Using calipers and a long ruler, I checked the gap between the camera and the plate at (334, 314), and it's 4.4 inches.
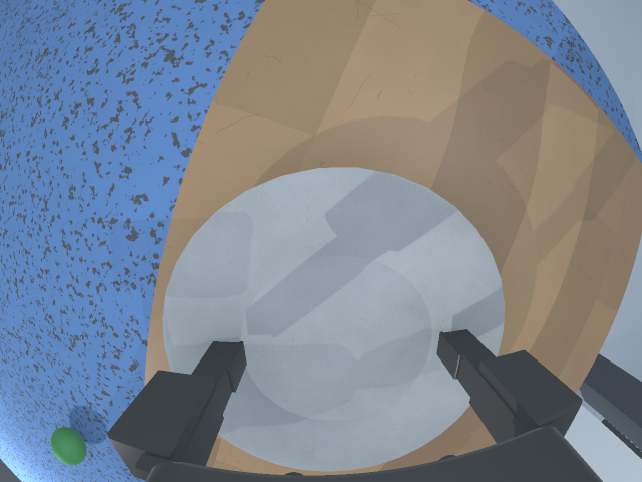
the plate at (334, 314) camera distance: 4.4 inches
